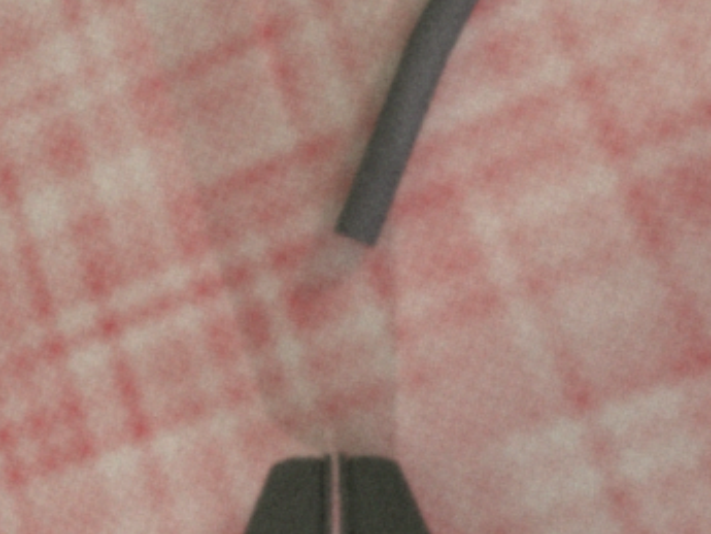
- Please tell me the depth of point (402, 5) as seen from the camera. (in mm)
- 104 mm
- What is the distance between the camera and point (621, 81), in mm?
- 97 mm
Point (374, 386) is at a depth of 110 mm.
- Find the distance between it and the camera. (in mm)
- 110 mm
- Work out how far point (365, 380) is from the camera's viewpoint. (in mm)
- 110 mm
